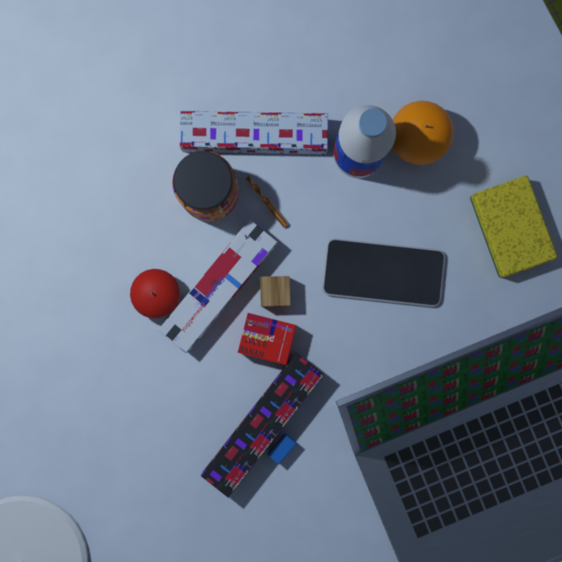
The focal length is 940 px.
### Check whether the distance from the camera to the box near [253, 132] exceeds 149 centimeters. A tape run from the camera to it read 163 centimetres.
Yes.

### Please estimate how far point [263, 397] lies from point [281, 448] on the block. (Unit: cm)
9.8

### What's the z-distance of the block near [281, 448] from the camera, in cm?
162.7

